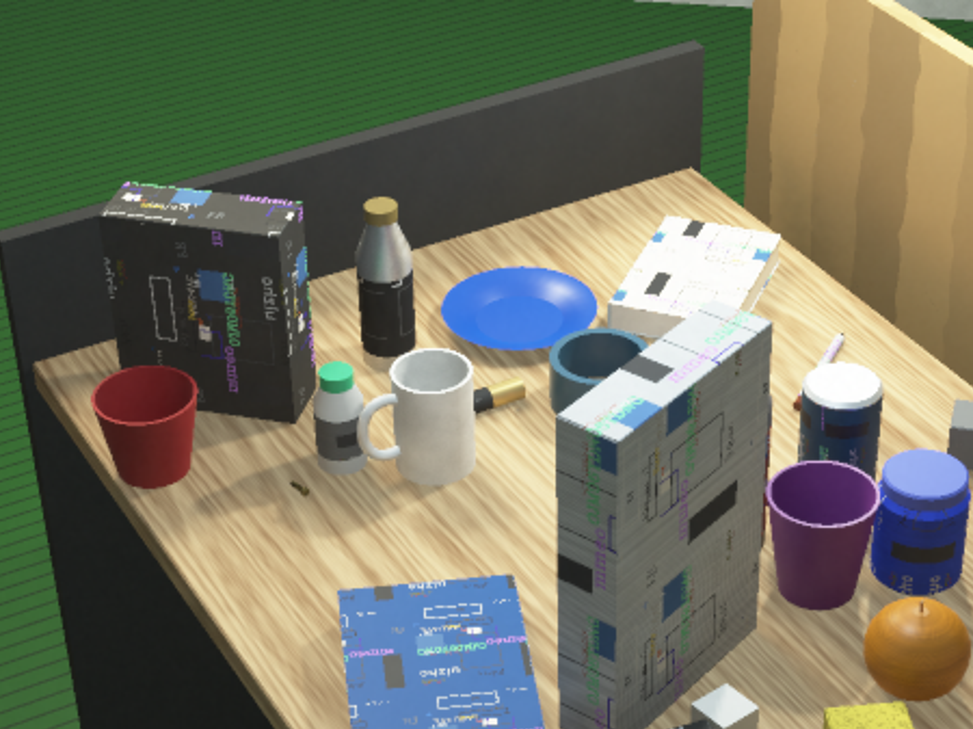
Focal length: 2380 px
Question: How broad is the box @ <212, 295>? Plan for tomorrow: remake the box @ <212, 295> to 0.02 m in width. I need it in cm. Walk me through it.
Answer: Depth ≈ 210.5 cm
Edges: (112, 311), (308, 294)
Span in the image = sqrt((308 - 112)^2 + (311 - 294)^2) = 197 px
True span = depth * span in the image / focal length = 210.5 * 197 / 2380 = 17.4 cm
